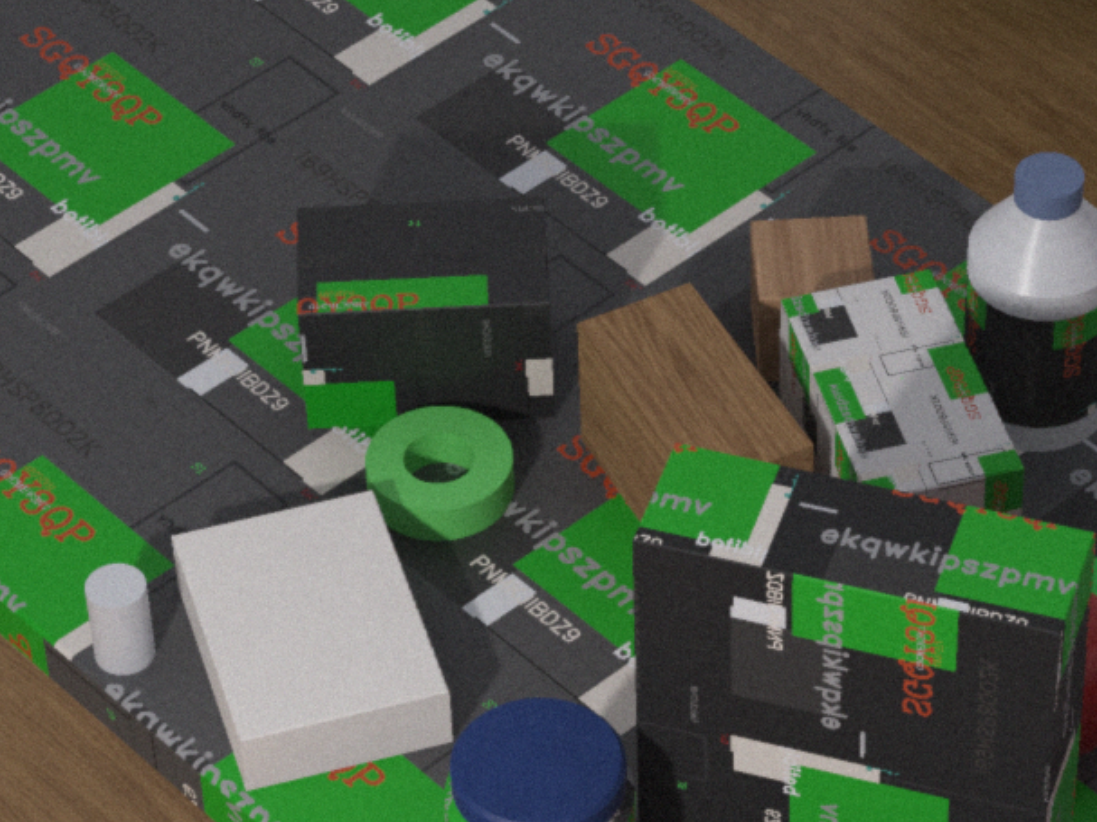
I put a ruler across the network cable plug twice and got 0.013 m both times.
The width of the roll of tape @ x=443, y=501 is 0.06 m.
